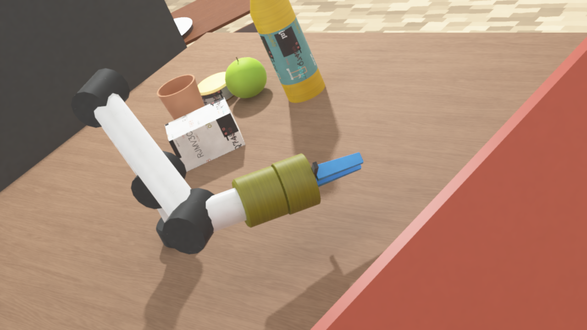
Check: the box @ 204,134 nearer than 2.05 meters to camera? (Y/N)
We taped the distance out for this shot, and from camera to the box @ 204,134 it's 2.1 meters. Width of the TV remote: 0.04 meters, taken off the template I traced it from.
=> N.
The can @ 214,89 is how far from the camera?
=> The camera is 2.32 meters from the can @ 214,89.
